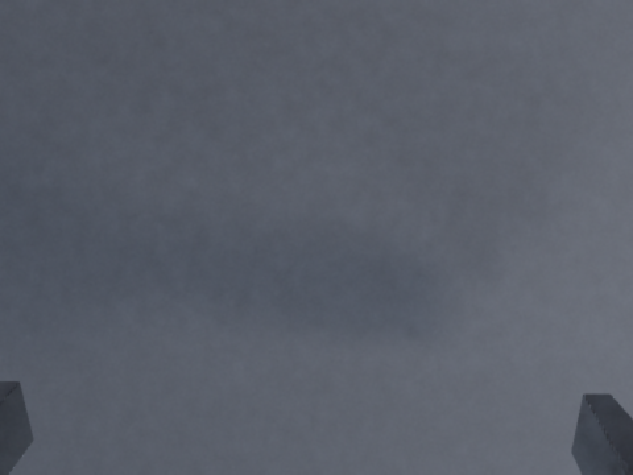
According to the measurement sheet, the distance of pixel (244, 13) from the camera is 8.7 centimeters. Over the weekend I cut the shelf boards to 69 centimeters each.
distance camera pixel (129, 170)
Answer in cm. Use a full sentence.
Along the camera's viewing axis, pixel (129, 170) is 9.8 centimeters out.

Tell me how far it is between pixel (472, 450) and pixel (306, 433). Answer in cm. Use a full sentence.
A string stretched from pixel (472, 450) to pixel (306, 433) would measure 3.2 centimeters.

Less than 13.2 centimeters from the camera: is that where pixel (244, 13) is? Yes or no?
yes

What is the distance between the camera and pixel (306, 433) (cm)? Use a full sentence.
The distance between the lens and pixel (306, 433) is 11.4 centimeters.

